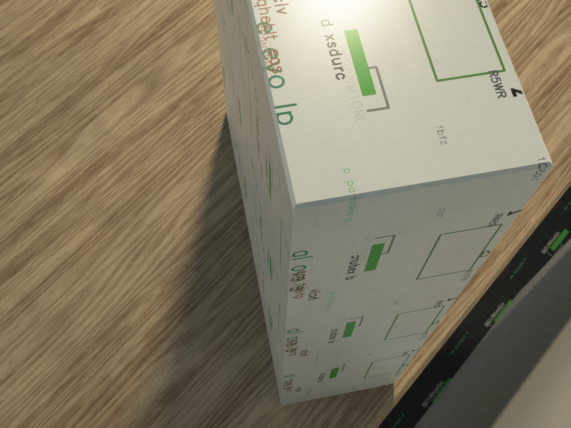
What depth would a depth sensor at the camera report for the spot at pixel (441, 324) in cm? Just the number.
34.5

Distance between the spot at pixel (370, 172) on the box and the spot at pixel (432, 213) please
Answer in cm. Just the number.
2.1

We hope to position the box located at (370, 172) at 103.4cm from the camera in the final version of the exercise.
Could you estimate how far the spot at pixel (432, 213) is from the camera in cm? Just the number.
15.4

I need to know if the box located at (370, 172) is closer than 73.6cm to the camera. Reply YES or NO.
YES.

